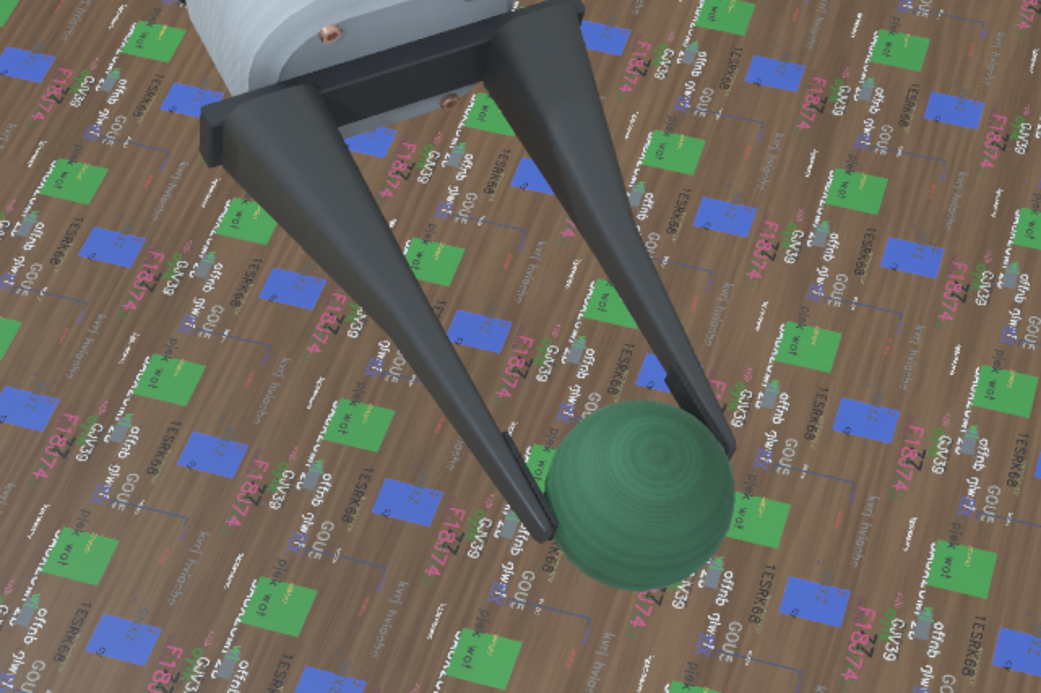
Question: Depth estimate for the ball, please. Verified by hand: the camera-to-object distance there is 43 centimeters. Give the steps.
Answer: Depth = 43.0 cm, as given
There's nothing to calculate: the depth is 43.0 cm.
